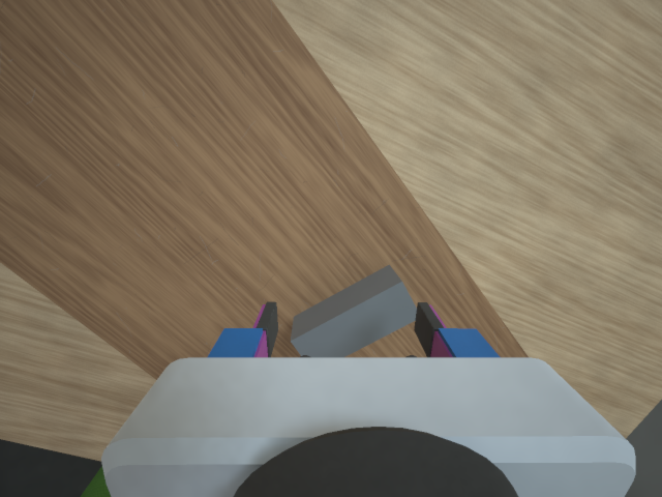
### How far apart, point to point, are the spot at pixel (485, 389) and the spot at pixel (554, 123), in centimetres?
Roughly 19.1 cm in a straight line.

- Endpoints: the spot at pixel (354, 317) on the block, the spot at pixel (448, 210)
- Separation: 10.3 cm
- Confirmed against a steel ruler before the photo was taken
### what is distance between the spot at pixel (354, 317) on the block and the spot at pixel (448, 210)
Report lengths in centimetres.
The answer is 10.3 cm.

